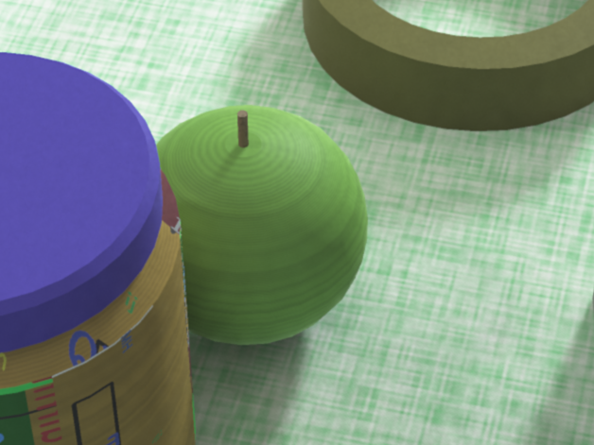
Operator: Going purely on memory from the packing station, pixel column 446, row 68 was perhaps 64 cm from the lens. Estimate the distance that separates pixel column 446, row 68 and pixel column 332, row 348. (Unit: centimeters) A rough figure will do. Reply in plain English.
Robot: The vector from pixel column 446, row 68 to pixel column 332, row 348 has a length of 9 cm.
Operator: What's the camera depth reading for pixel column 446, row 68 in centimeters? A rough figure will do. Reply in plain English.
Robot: Pixel column 446, row 68 is at a depth of 52 cm.
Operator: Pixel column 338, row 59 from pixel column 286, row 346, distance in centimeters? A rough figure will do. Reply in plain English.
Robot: The 3D distance between pixel column 338, row 59 and pixel column 286, row 346 comes to 10 cm.
